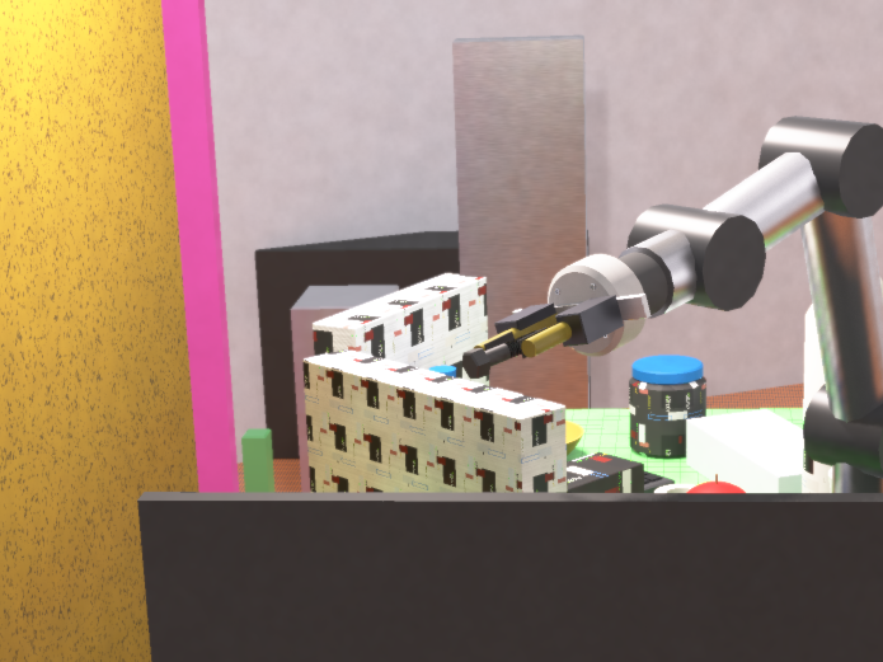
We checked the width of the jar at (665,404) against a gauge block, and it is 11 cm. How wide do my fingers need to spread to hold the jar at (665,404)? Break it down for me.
Real size ≈ 11.0 cm (as stated)
So the width is 11.0 cm.
